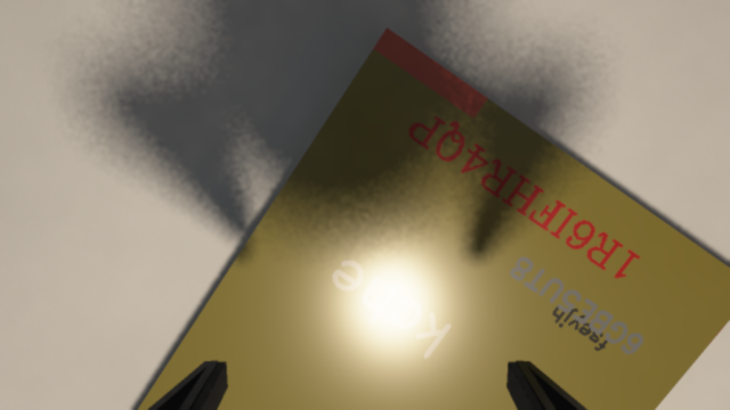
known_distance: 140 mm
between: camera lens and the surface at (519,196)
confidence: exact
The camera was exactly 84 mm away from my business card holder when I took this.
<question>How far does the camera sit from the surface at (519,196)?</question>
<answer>140 mm</answer>
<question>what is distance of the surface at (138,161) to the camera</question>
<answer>~147 mm</answer>
